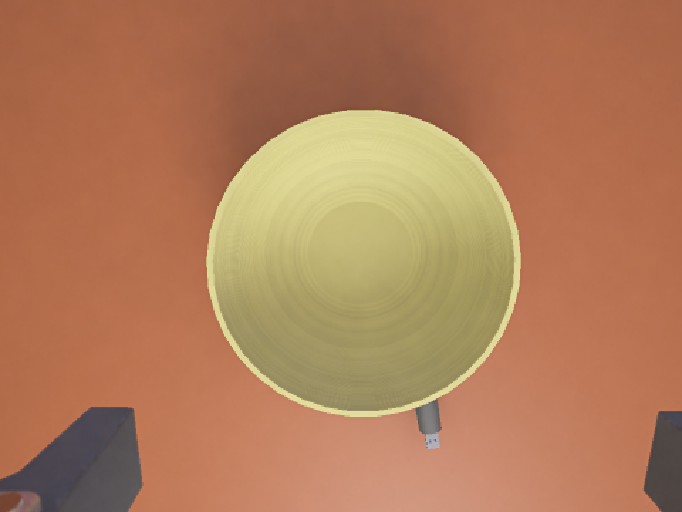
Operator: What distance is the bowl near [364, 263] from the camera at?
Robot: Roughly 28.9cm from the viewpoint.
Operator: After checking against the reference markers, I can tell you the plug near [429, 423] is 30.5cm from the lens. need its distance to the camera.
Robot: It's 30.5cm.
